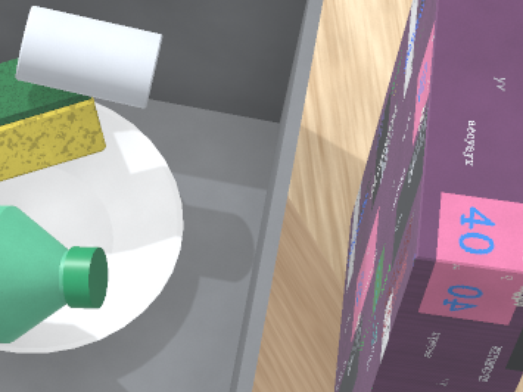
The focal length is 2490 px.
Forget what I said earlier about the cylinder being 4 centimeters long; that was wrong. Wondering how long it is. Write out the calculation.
Depth ≈ 123.2 cm
Edges: (22, 41), (154, 71)
Apparent size = √((154 - 22)² + (71 - 41)²) = 135 px
Physical size = depth × apparent size / focal length = 123.2 × 135 / 2490 = 6.7 cm
